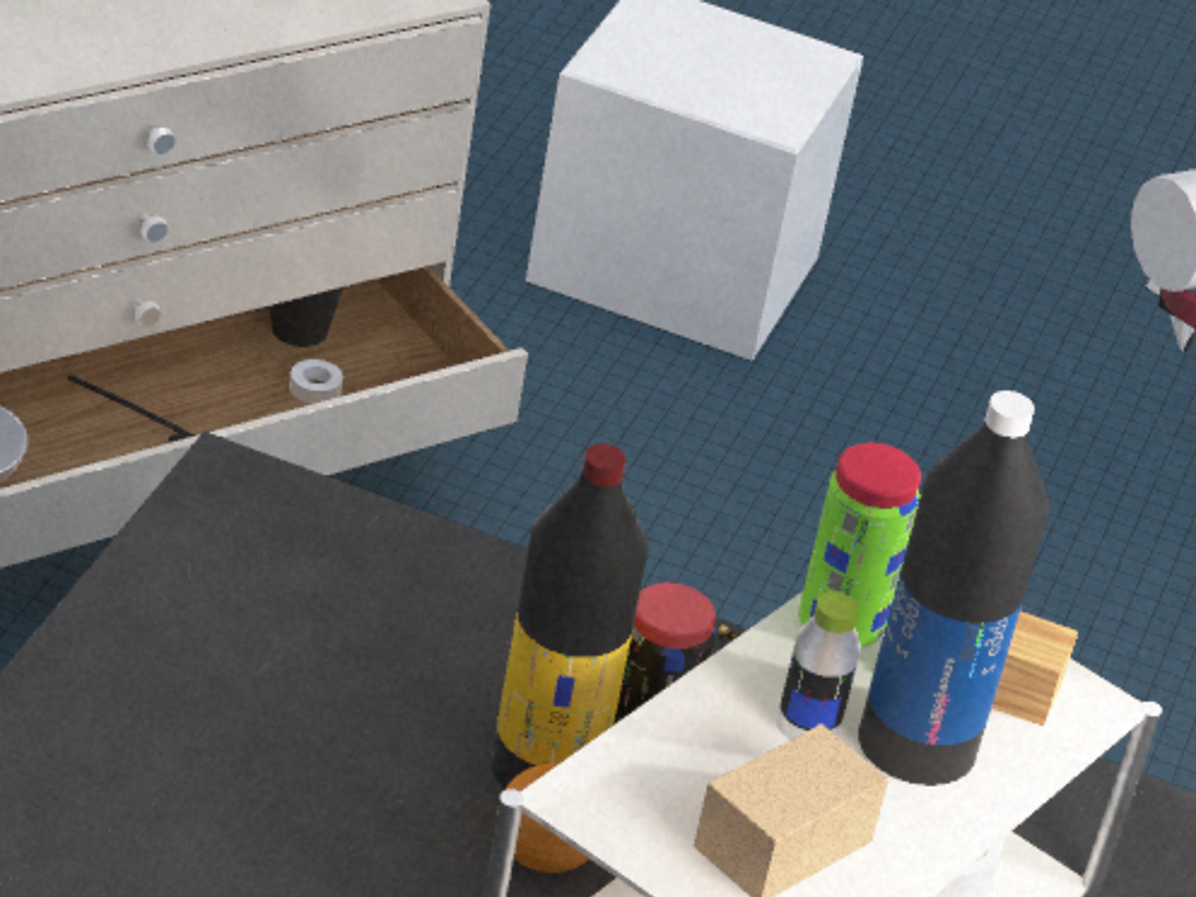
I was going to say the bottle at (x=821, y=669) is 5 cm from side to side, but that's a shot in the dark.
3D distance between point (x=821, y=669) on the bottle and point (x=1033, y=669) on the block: 18 cm
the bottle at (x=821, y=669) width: 4 cm
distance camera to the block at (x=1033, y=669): 254 cm
